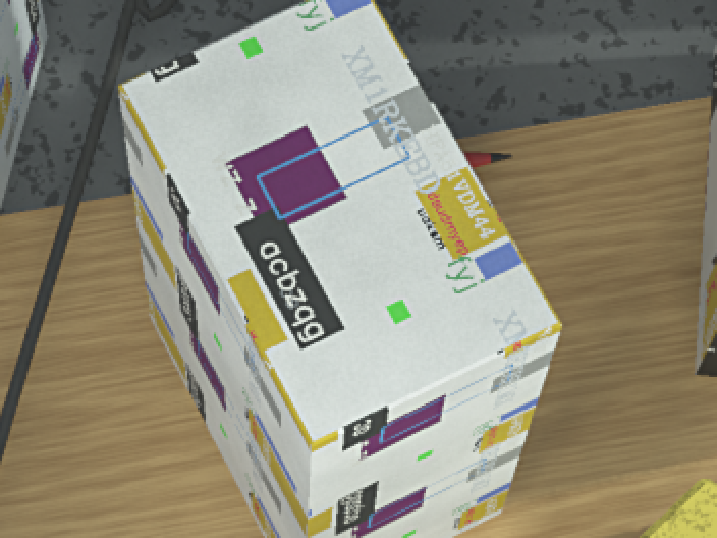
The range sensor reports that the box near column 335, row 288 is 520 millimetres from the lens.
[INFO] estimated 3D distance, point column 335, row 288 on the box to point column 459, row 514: 135 millimetres
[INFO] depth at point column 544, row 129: 704 millimetres
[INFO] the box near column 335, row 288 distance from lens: 520 millimetres
